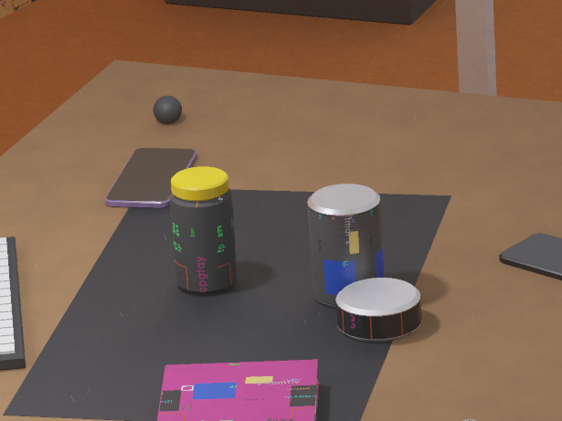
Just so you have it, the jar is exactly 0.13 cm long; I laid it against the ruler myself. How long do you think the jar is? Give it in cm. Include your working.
0.13 cm can't be right, so I'll go by the picture.
Distance ~ 357.7 cm
Opposite edges: (198, 167), (208, 293)
Span in pixels = sqrt((208 - 198)**2 + (293 - 167)**2) = 126 px
Focal length ~ 3480 px
Physical span = distance * span in pixels / focal length = 357.7 * 126 / 3480 = 13.0 cm
